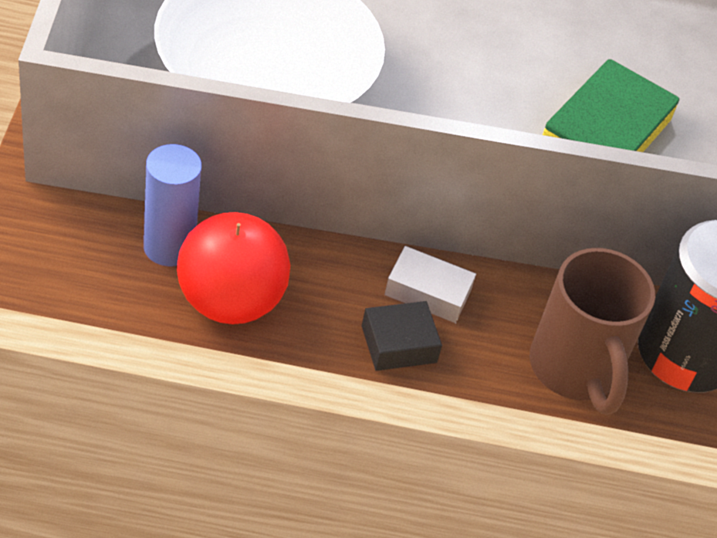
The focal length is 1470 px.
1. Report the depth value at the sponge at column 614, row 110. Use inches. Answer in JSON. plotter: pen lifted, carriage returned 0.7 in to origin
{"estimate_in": 46.5}
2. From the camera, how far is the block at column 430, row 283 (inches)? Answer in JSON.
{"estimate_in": 41.4}
